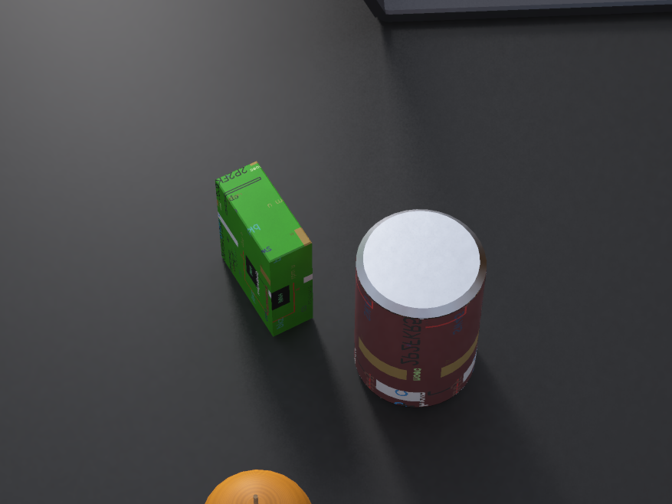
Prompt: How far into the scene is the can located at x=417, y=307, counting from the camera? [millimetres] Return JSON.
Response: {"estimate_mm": 1061}

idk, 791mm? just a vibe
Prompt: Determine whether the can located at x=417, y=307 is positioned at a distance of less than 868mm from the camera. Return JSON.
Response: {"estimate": false}

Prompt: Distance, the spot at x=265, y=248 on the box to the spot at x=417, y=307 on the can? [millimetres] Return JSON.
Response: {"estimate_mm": 106}

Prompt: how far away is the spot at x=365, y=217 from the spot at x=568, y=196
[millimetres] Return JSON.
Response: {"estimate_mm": 133}

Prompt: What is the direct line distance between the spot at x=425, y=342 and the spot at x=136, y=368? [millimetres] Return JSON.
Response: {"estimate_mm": 192}

